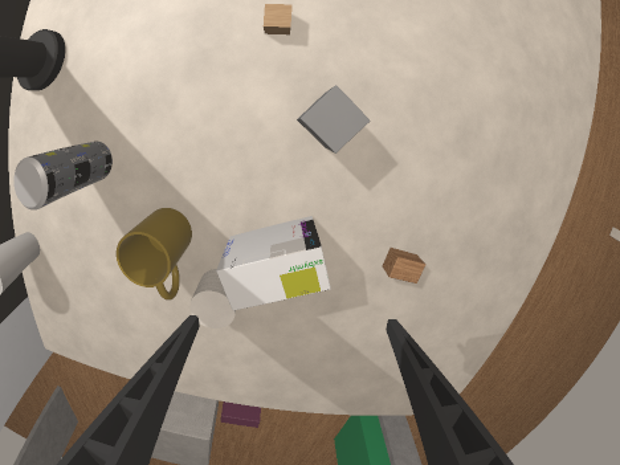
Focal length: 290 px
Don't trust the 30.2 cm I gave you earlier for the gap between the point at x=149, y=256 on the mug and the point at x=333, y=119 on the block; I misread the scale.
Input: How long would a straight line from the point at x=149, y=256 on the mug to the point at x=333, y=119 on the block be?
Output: Approx. 27 cm.
